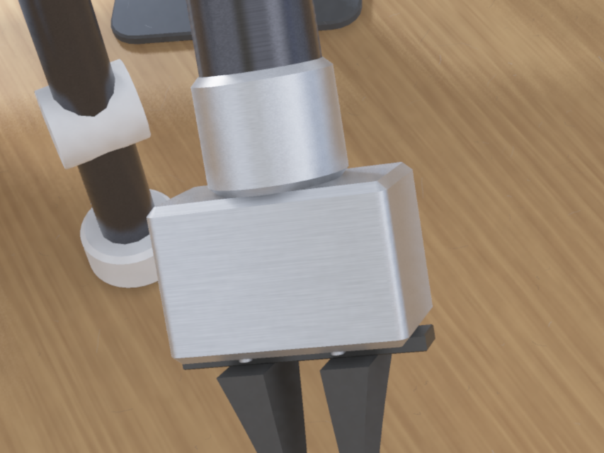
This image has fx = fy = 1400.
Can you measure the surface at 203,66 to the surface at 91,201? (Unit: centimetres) My estimate is 52.4 cm.
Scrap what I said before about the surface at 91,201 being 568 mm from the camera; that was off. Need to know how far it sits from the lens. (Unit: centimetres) The depth is 98.8 cm.
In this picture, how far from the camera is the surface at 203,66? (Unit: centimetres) 47.8 cm or so.
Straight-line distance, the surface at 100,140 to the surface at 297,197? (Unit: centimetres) ~47.4 cm
